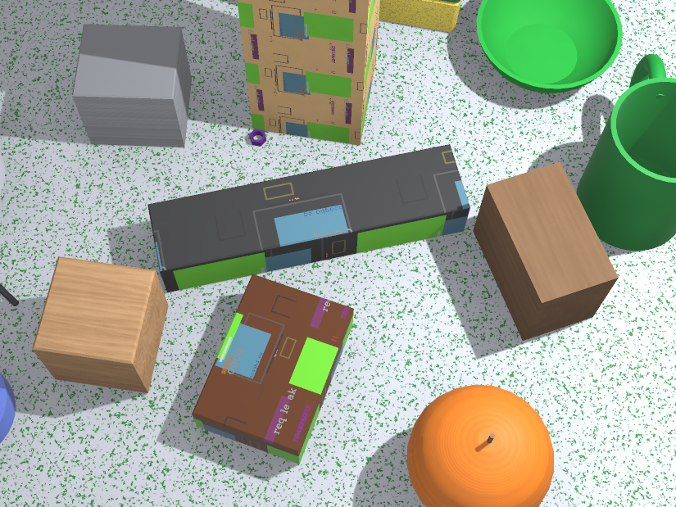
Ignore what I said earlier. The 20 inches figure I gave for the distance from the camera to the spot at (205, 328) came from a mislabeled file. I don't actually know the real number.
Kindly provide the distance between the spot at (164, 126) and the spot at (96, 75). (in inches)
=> 2
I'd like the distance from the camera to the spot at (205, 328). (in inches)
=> 25
